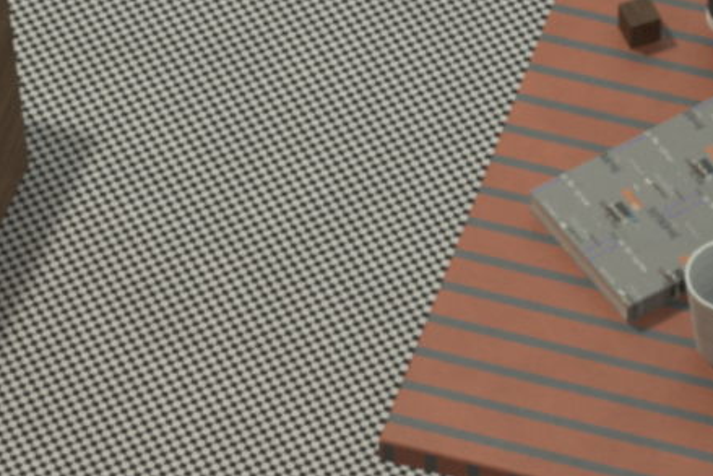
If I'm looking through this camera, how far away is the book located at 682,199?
4.06 m
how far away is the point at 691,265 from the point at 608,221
0.14 m
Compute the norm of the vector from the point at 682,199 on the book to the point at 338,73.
1.33 m
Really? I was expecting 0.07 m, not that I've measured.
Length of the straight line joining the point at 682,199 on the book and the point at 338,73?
1.33 m
